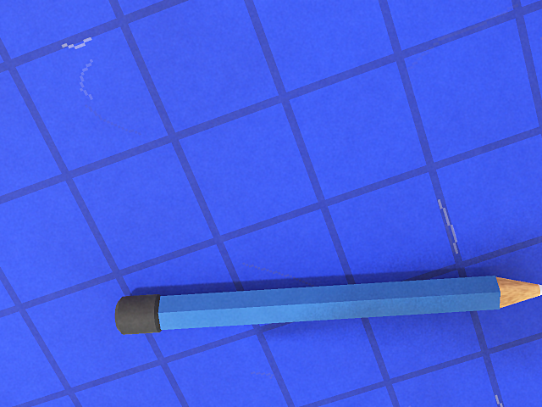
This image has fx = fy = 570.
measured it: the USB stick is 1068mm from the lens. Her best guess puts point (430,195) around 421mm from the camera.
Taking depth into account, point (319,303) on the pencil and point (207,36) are 68mm apart.
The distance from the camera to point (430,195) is 140mm.
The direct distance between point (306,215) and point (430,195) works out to 31mm.
